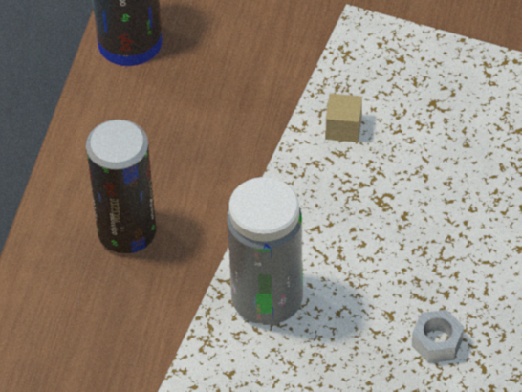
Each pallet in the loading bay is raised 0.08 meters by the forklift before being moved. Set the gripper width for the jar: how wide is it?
0.06 meters

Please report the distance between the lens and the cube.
2.05 meters

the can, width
0.05 meters

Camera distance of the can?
1.93 meters

